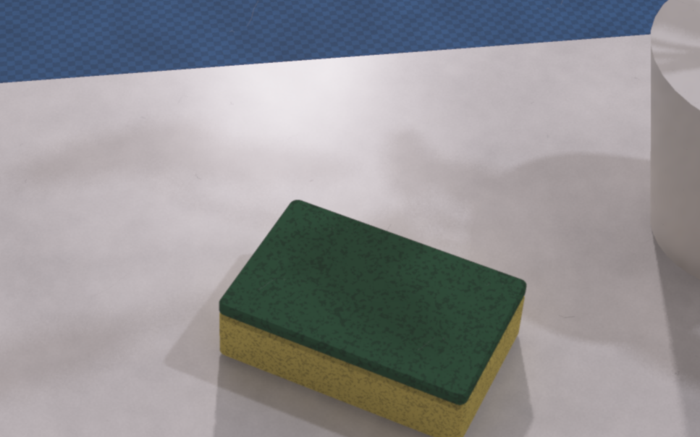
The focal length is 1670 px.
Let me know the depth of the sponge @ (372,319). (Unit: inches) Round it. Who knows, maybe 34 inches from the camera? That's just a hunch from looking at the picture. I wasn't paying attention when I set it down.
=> approximately 26 inches
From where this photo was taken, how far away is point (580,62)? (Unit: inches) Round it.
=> approximately 32 inches
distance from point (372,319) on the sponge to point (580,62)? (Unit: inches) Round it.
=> approximately 9 inches
